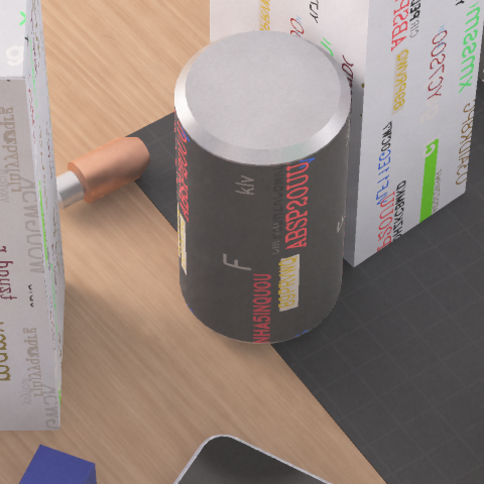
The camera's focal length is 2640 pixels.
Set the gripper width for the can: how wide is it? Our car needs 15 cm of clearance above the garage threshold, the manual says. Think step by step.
Depth ≈ 100.7 cm
Edges: (176, 187), (346, 187)
Apparent size = 346 − 176 = 170 px
Real size = depth × apparent size / focal length = 100.7 × 170 / 2640 = 6.5 cm
